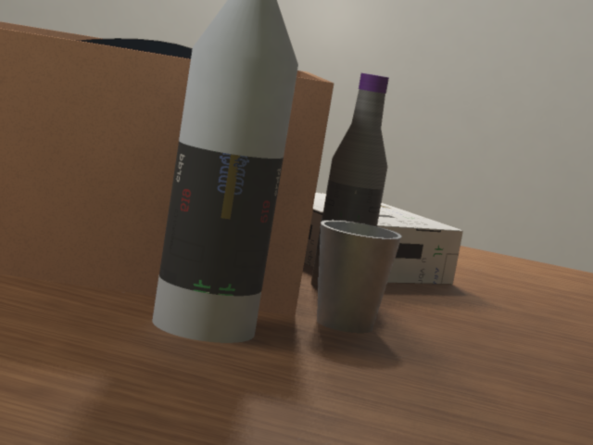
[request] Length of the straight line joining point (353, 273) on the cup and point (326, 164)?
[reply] 356.4 centimeters
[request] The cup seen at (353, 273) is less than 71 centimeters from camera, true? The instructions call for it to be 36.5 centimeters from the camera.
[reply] nope
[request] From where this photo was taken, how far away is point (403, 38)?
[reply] 447.2 centimeters
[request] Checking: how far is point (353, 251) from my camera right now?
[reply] 100.3 centimeters
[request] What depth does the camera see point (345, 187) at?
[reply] 116.5 centimeters
